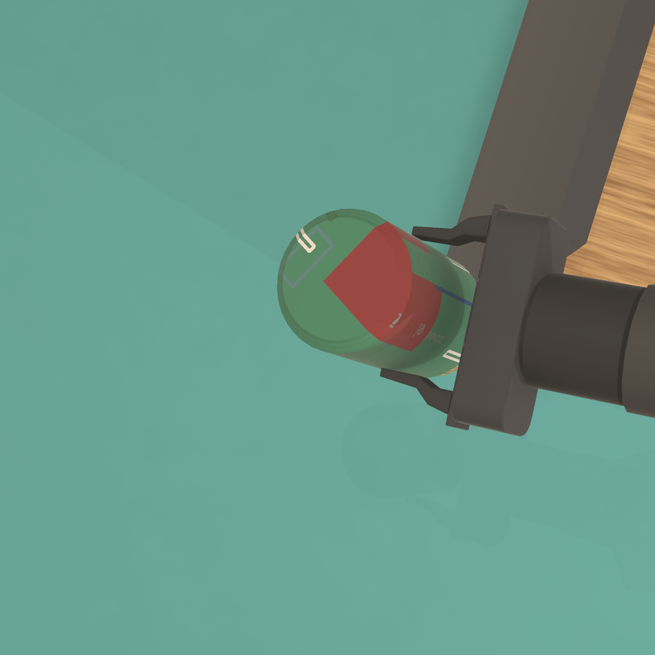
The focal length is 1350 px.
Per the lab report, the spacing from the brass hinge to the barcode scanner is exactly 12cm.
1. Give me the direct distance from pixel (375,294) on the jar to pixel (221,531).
103.9cm
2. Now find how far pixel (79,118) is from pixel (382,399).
51.9cm
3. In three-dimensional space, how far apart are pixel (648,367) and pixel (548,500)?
104.6cm
